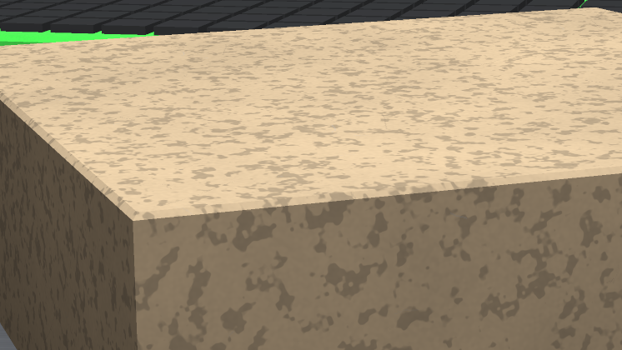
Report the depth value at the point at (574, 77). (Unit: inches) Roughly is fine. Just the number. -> 12
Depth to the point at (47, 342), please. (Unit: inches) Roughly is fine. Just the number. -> 11
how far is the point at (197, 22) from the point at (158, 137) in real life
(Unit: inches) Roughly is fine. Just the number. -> 13
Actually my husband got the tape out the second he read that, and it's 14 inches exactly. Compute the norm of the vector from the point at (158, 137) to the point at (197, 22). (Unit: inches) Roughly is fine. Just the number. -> 14
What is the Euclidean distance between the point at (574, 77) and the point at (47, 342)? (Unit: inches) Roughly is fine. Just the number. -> 4
